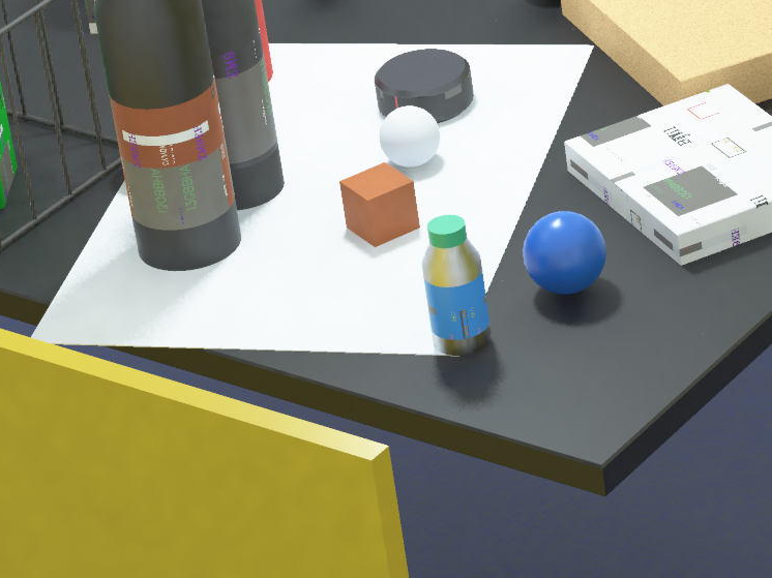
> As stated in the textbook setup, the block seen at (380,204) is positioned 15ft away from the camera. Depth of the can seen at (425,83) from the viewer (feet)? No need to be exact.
The distance between the lens and the can seen at (425,83) is 16ft.
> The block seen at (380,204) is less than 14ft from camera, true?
no
